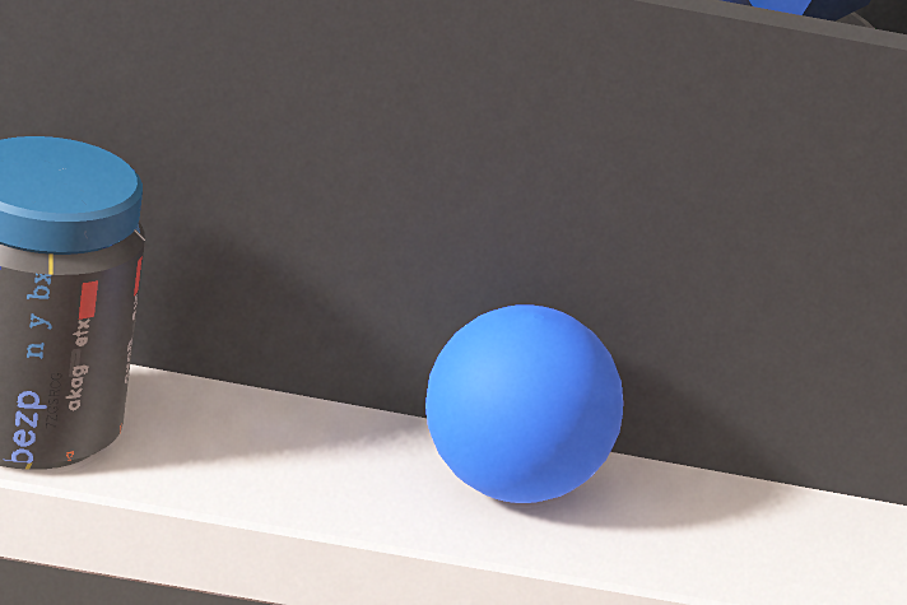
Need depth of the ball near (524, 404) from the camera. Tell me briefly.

Depth: 1.4m.

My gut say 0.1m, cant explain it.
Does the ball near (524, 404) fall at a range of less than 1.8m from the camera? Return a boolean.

true

